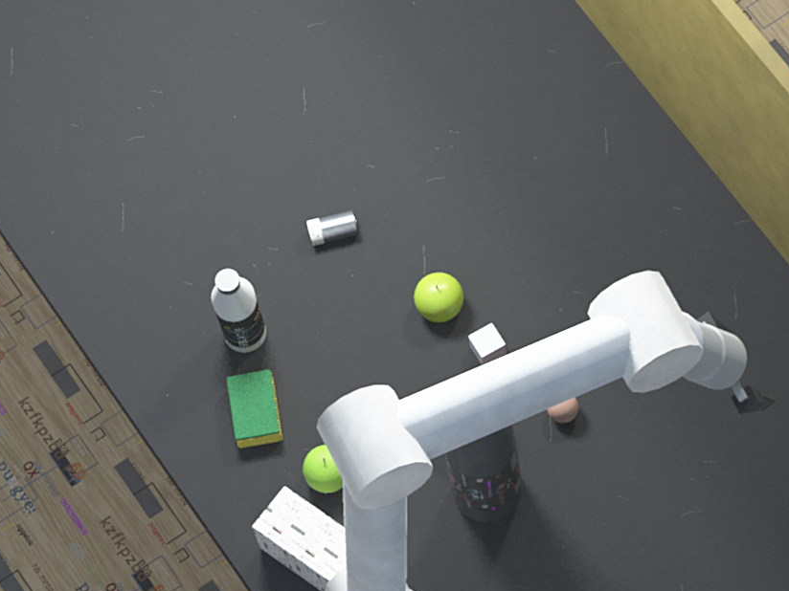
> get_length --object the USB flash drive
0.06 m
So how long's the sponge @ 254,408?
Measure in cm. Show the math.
Distance ≈ 410.8 cm
Edges: (248, 373), (259, 443)
Size in pixels = √((259 − 248)² + (443 − 373)²) = 71 px
Focal length ≈ 3210 px
True size = distance × size in pixels ÷ focal length = 410.8 × 71 ÷ 3210 = 9.1 cm
